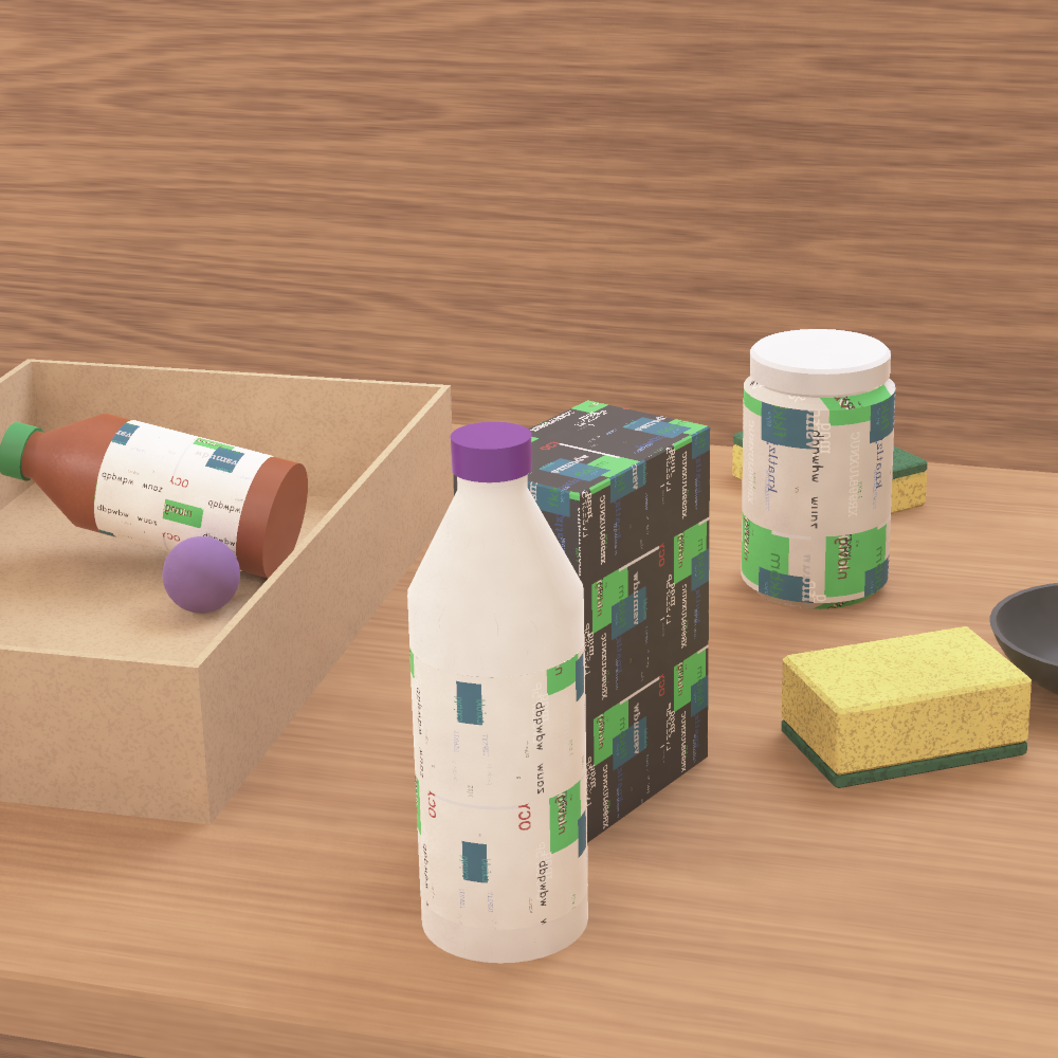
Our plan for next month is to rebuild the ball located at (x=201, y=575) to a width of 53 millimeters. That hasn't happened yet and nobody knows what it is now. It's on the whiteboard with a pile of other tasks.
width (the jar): 76 millimeters
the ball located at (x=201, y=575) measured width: 39 millimeters
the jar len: 144 millimeters
